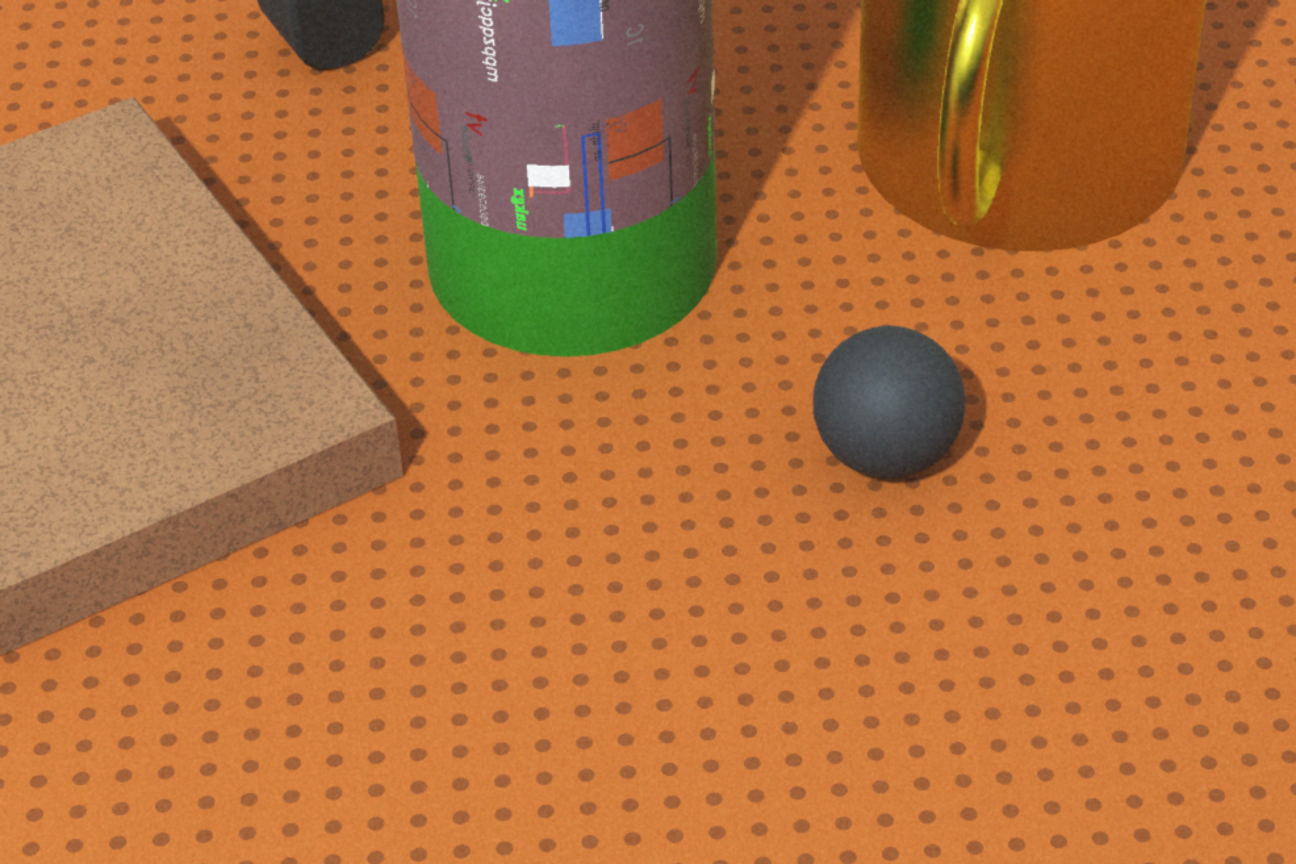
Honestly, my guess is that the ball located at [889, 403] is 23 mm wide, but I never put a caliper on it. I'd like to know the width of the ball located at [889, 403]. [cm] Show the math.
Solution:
Depth ≈ 68.5 cm
Opposite edges: (812, 402), (965, 402)
Span in pixels = 965 - 812 = 153 px
Focal length ≈ 2870 px
Actual span = depth · span in pixels / focal length = 68.5 · 153 / 2870 = 3.7 cm
